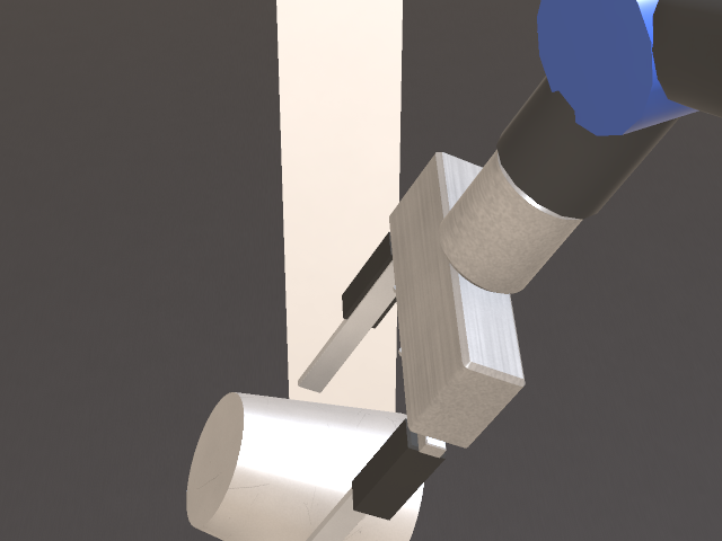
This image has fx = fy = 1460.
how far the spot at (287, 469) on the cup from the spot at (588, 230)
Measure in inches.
85.7 inches
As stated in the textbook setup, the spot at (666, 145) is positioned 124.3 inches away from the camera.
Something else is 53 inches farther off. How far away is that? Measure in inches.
177.3 inches
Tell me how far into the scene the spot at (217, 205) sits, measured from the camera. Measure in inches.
115.7 inches
